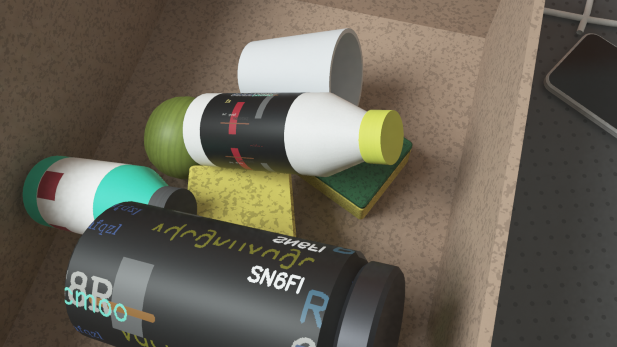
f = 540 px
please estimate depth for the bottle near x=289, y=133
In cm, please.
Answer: 30.4 cm
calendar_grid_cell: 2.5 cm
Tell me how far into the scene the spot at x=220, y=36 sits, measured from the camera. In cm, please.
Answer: 48.8 cm
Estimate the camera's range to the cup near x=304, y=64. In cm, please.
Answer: 36.5 cm
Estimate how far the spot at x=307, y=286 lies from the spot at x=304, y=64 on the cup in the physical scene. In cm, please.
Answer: 19.1 cm
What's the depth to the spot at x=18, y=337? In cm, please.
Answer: 39.4 cm
